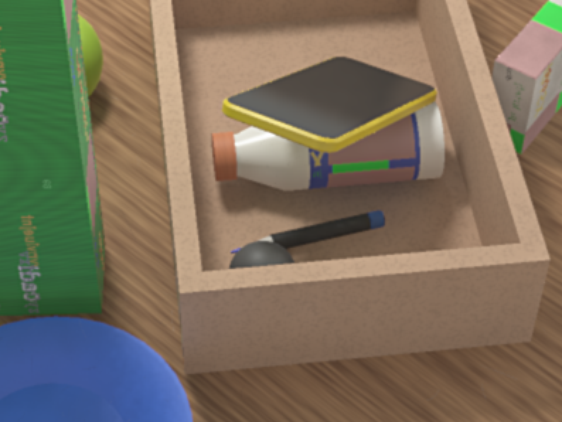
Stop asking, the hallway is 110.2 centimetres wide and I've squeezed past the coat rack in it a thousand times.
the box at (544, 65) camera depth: 88.7 centimetres.
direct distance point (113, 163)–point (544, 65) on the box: 27.8 centimetres.
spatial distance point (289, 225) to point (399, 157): 7.9 centimetres.
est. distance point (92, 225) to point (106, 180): 11.9 centimetres.
